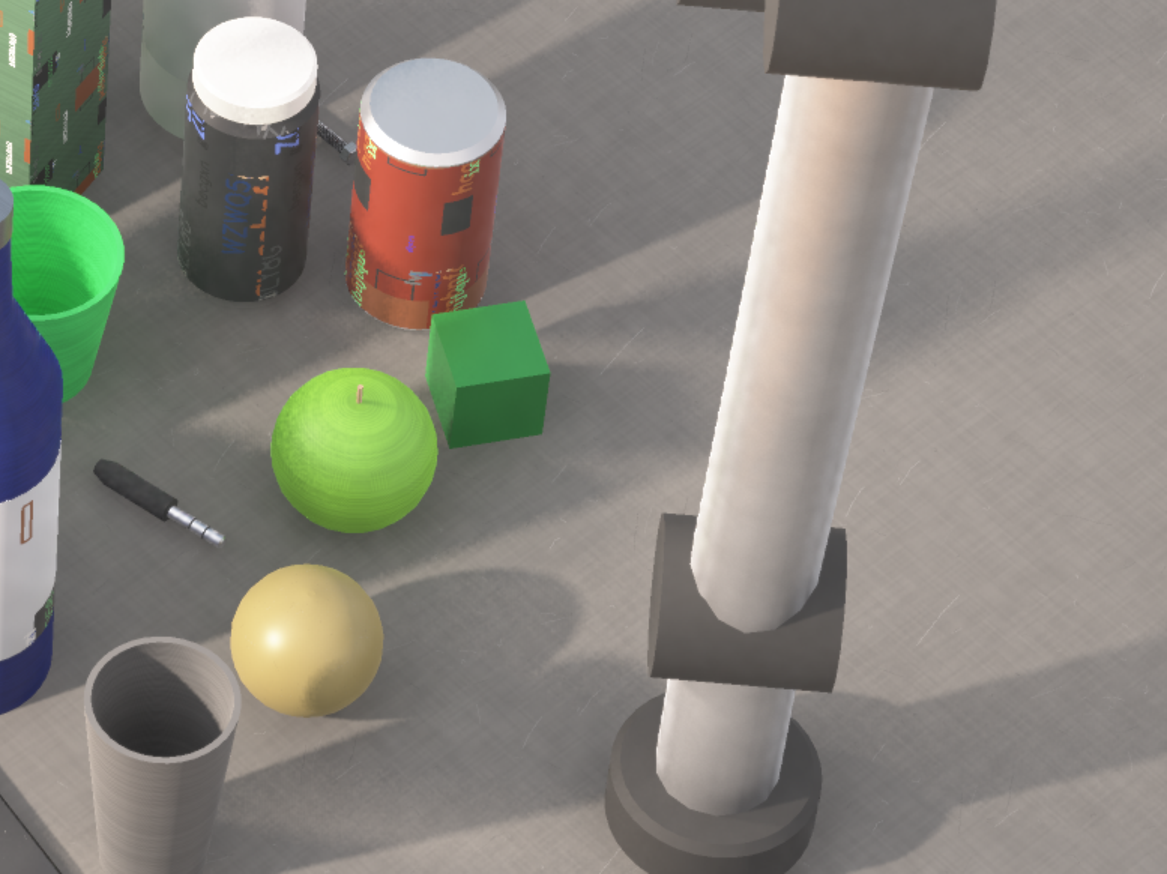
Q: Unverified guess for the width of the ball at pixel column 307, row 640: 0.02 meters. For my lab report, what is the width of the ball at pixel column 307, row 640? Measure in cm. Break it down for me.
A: Depth ≈ 265.7 cm
Edge pixels: (232, 641), (382, 641)
Size in the image = 382 − 232 = 150 px
Focal length ≈ 6140 px
True size = depth × size in the image / focal length = 265.7 × 150 / 6140 = 6.5 cm
